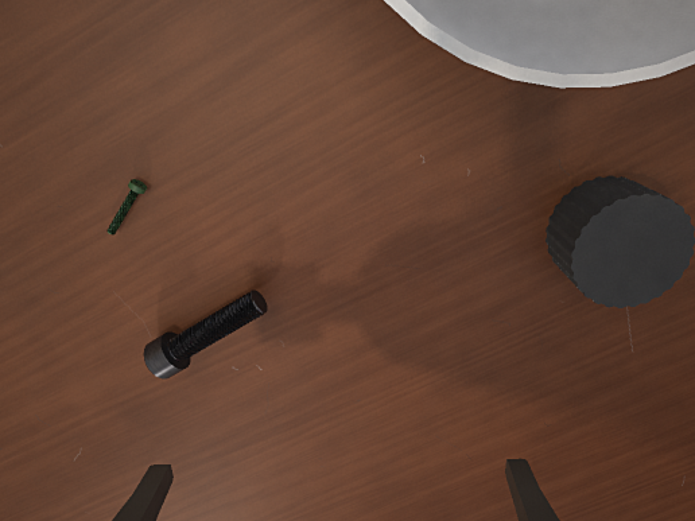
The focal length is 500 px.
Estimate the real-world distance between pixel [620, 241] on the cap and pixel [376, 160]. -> about 84 mm
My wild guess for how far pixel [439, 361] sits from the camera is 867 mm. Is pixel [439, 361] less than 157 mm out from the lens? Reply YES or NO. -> NO
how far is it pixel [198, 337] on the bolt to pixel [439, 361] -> about 95 mm
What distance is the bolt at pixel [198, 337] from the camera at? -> about 184 mm
